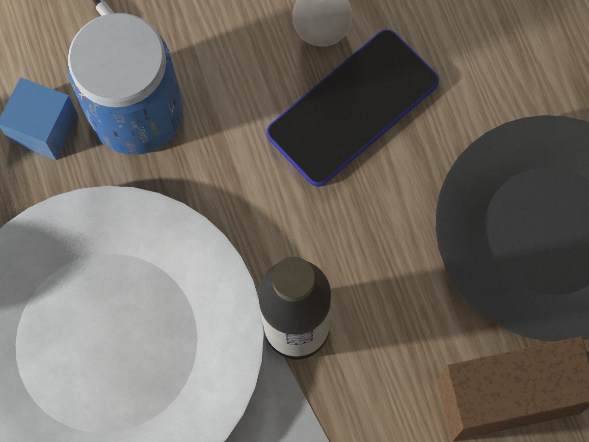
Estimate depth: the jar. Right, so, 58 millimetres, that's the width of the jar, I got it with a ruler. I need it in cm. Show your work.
Physical size = 5.8 cm, as given
Endpoints: (81, 105), (172, 62)
Size in pixels = sqrt((172 - 81)**2 + (105 - 62)**2) = 101 px
Focal length ~ 1260 px
Depth = focal length * physical size / size in pixels = 1260 * 5.8 / 101 = 72.4 cm
